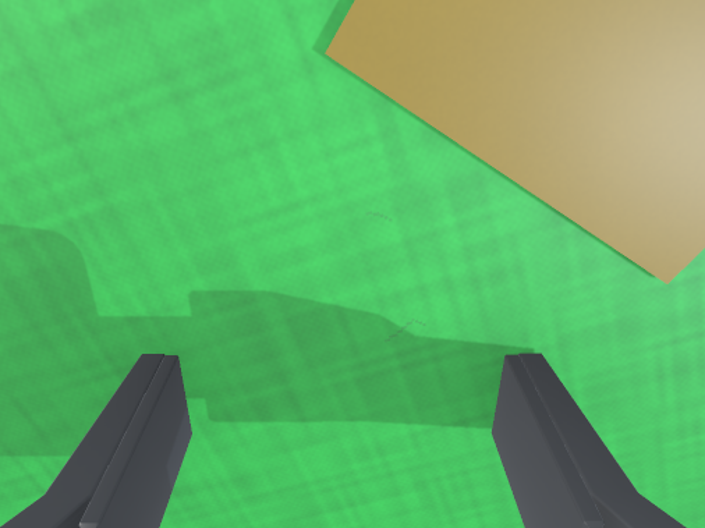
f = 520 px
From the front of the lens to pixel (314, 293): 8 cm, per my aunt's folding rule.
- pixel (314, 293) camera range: 8 cm.
